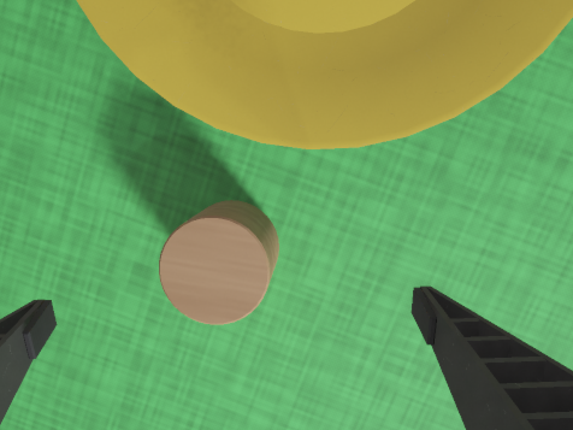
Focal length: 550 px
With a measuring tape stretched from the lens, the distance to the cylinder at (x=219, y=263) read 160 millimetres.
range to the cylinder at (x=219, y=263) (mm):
160
